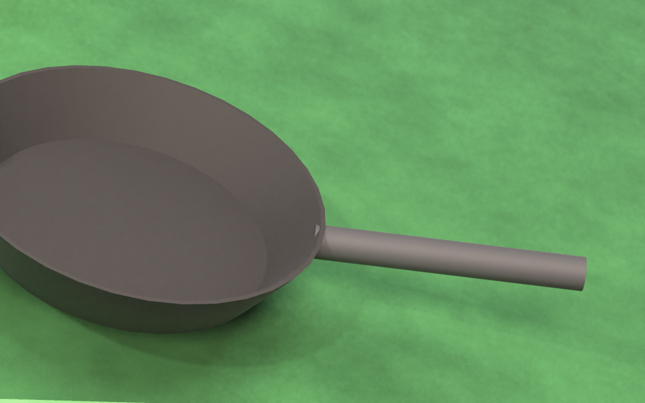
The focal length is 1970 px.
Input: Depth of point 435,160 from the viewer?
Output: 1427 mm
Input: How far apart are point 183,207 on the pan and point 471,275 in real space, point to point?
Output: 194 mm
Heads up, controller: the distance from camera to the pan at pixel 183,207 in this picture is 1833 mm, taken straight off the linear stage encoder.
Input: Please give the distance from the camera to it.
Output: 1833 mm
